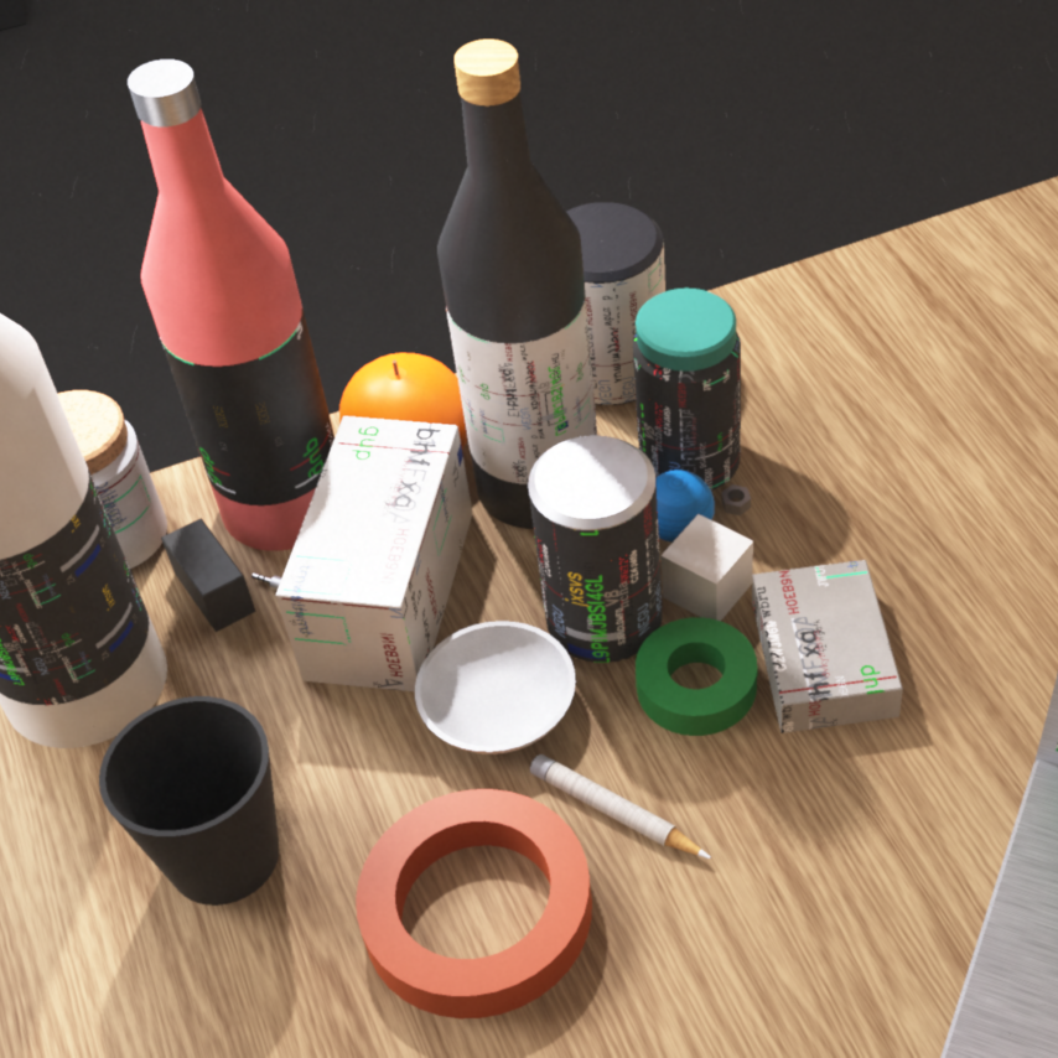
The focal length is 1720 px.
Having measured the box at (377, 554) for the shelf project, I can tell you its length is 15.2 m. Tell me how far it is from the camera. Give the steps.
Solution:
15.2 m can't be right, so I'll go by the picture.
Actual size ~ 15.2 cm
Edges: (336, 683), (412, 423)
Apparent size = sqrt((412 - 336)**2 + (683 - 423)**2) = 271 px
Distance from the camera = focal length * actual size / apparent size = 1720 * 15.2 / 271 = 96.5 cm
